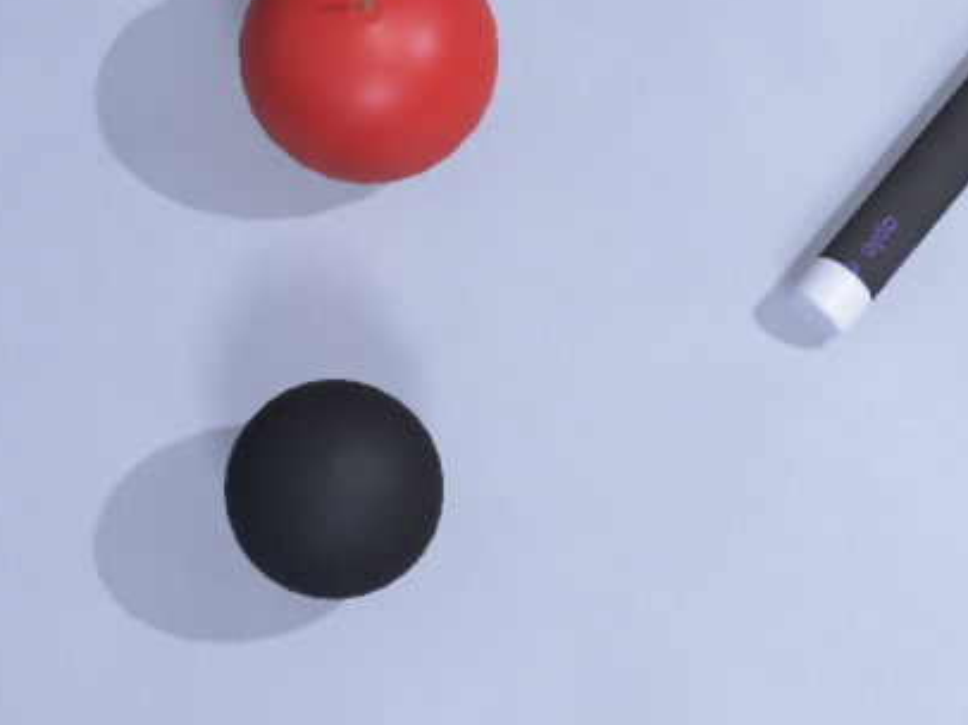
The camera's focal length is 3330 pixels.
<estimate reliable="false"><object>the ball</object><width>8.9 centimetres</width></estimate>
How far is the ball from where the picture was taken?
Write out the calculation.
Real size ≈ 5.5 cm
Edge pixels: (225, 490), (442, 490)
Size in pixels = 442 − 225 = 217 px
Distance = focal length × real size / size in pixels = 3330 × 5.5 / 217 = 84.4 cm
